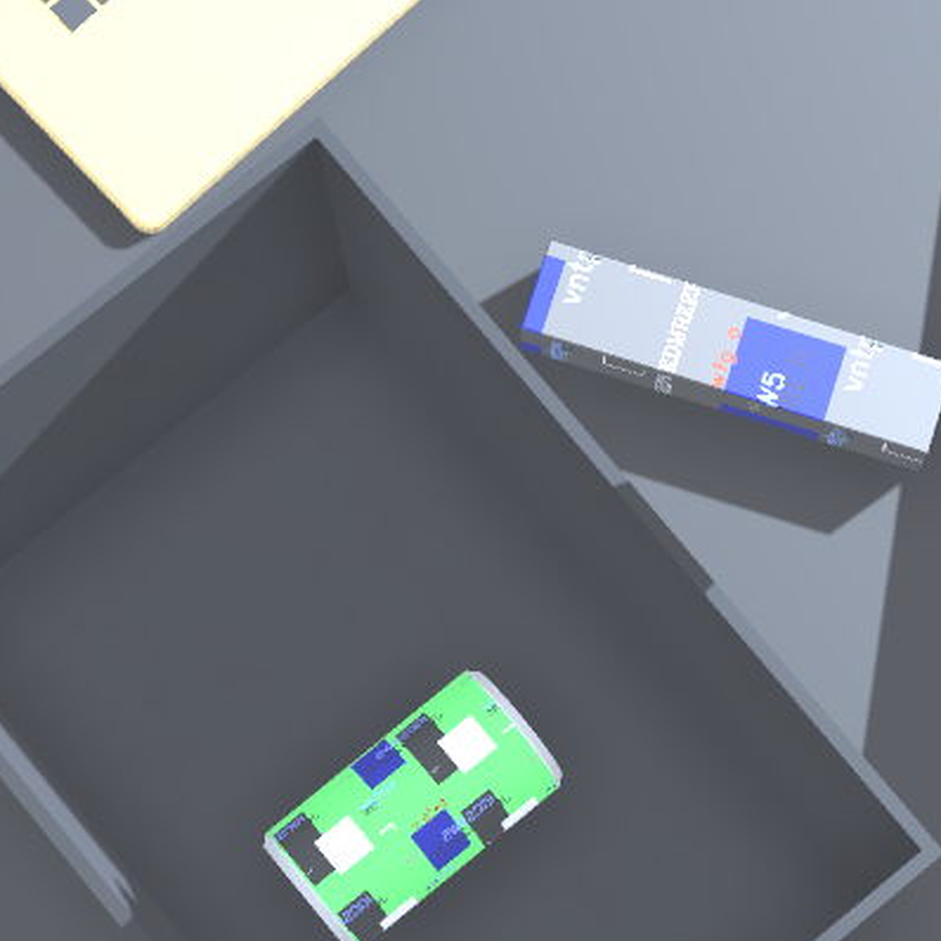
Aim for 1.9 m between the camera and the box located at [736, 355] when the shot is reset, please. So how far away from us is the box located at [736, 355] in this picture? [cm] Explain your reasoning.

Physical size ≈ 19.1 cm
Endpoints: (534, 293), (938, 419)
Size in pixels = √((938 - 534)² + (419 - 293)²) = 423 px
Focal length ≈ 3140 px
Distance = focal length × physical size / size in pixels = 3140 × 19.1 / 423 = 141.8 cm
